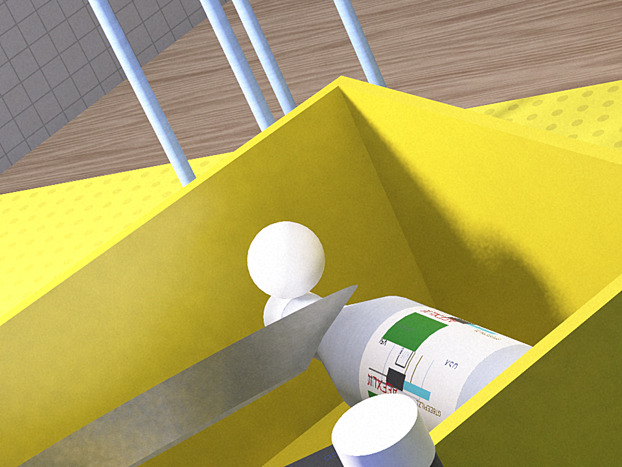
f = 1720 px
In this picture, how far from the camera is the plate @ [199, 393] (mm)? 718
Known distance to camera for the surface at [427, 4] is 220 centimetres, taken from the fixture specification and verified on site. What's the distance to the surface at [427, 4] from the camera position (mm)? 2200
